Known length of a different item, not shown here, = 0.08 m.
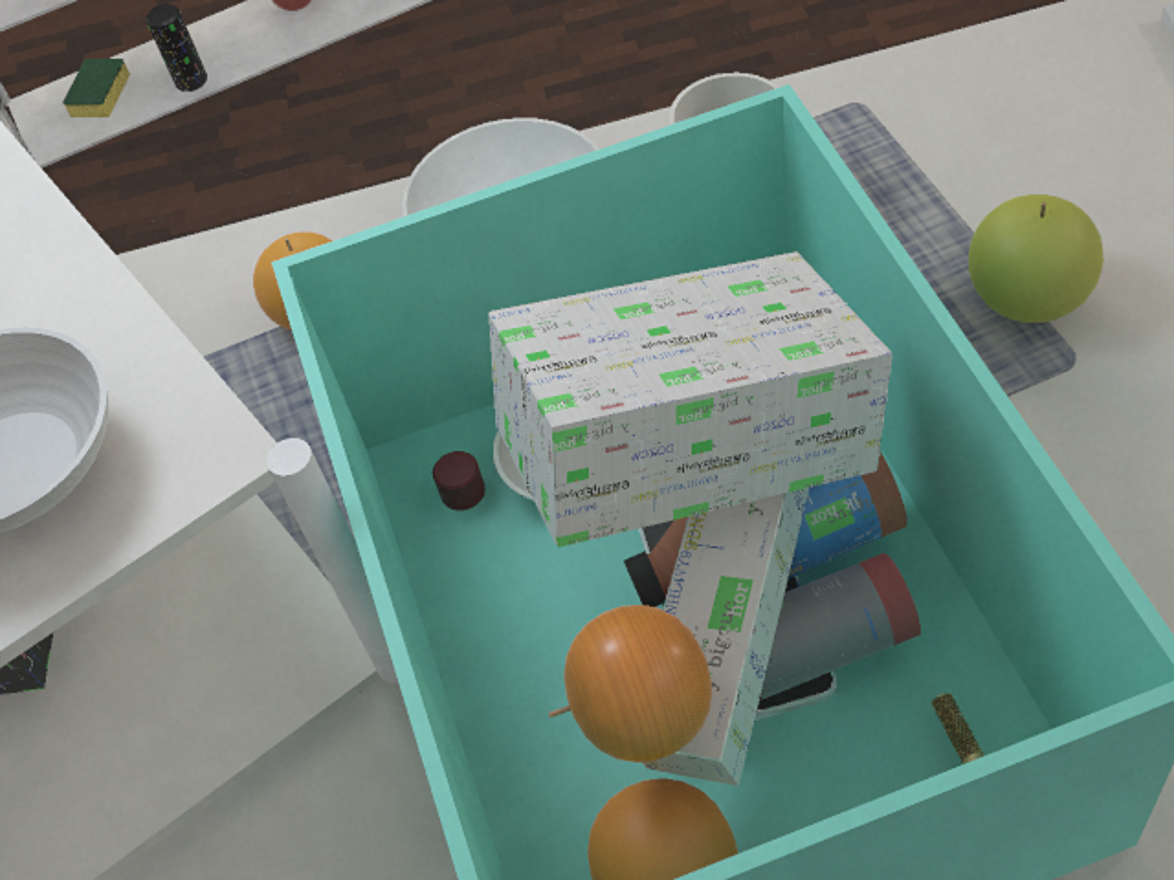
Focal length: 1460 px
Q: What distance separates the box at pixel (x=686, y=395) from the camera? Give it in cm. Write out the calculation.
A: Actual span ≈ 19.0 cm
Opposite edges: (499, 434), (890, 356)
Span in pixels = √((890 - 499)² + (434 - 356)²) = 399 px
Distance from the camera = focal length × actual span / span in pixels = 1460 × 19.0 / 399 = 69.5 cm
